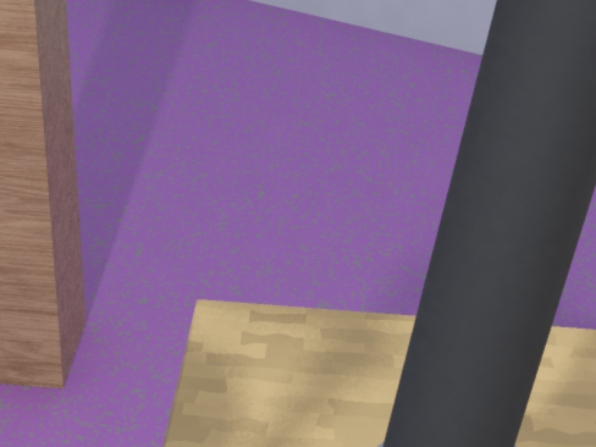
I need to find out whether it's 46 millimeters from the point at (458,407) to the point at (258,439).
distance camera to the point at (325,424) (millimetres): 820
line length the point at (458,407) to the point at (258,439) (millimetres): 405
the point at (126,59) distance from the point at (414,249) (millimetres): 988
